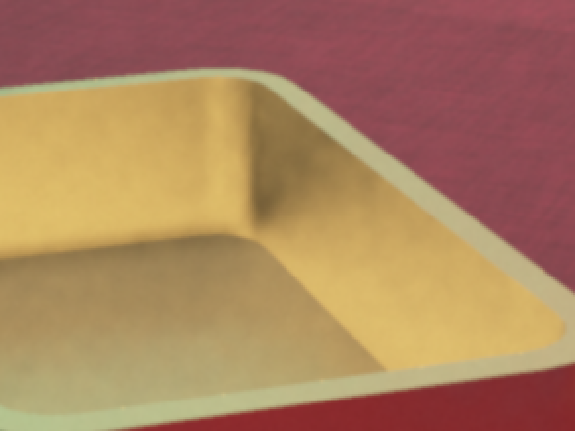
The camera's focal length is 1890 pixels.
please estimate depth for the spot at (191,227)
Looks like 314 millimetres.
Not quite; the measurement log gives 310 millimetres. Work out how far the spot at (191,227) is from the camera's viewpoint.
It's 310 millimetres, as stated.
